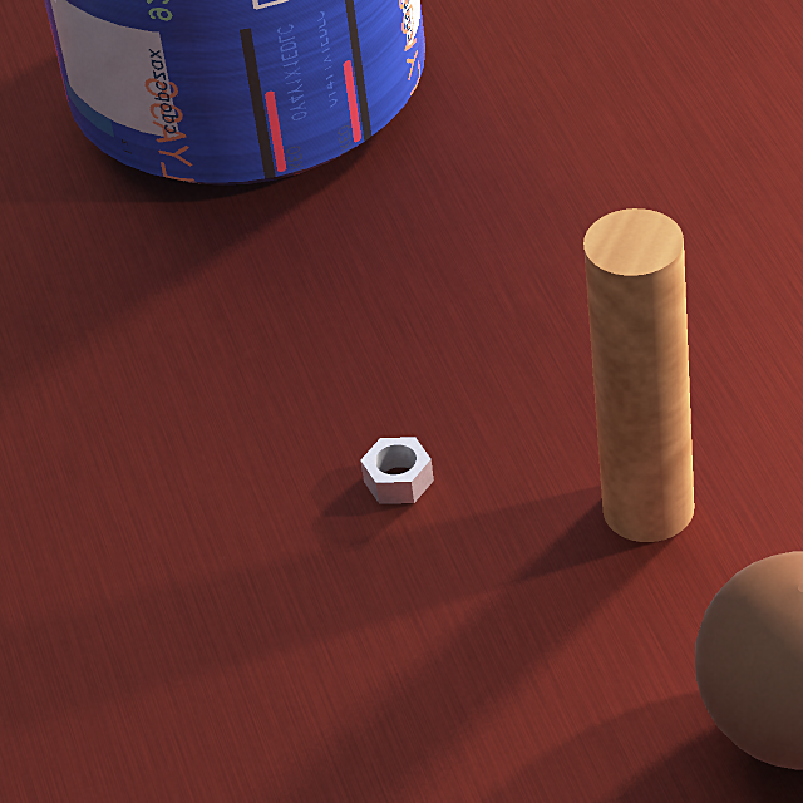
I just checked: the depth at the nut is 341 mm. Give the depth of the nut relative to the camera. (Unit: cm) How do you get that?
Distance from the camera ≈ 34.1 cm (your figure)
So the depth is 34.1 cm.
